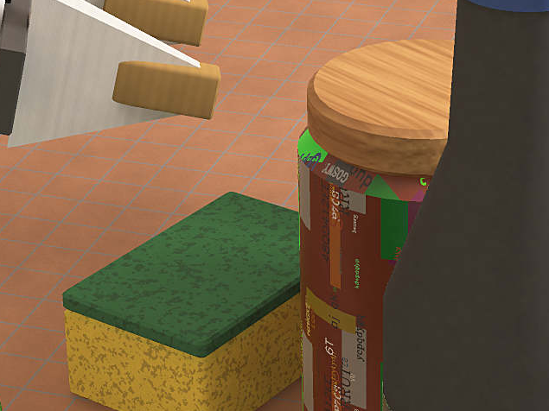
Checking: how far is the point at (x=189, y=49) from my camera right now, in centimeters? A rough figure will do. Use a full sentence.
The z-distance from the camera to the point at (x=189, y=49) is 98 centimetres.
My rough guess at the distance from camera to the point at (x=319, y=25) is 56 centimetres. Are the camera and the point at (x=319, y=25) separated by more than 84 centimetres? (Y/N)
Y.
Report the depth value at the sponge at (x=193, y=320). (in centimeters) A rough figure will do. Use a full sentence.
The scene depth at the sponge at (x=193, y=320) is 67 centimetres.
